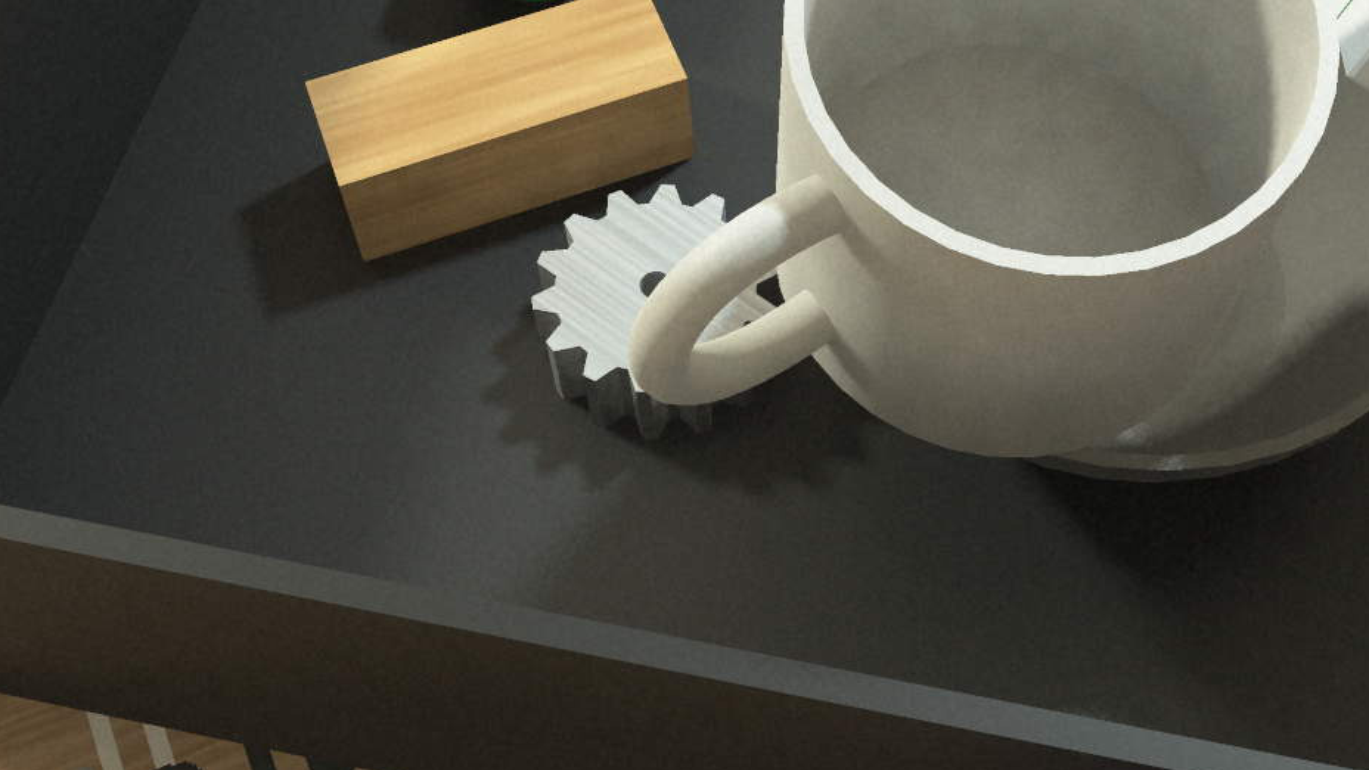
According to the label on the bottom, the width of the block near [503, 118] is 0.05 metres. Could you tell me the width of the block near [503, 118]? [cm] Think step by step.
Actual size = 5.0 cm (from the question)
So the width is 5.0 cm.
